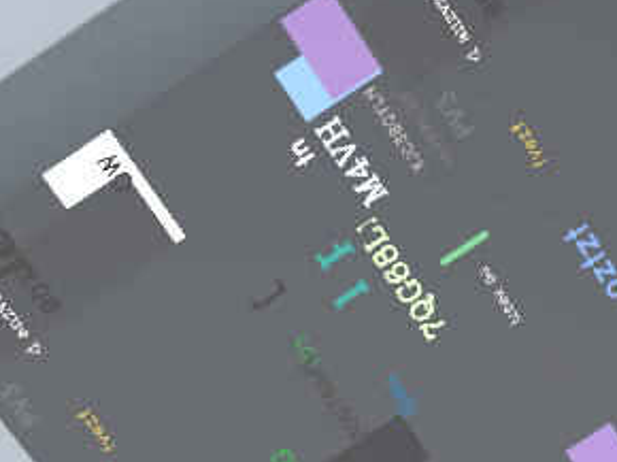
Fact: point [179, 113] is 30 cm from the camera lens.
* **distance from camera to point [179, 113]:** 30 cm
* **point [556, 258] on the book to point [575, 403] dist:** 3.6 cm
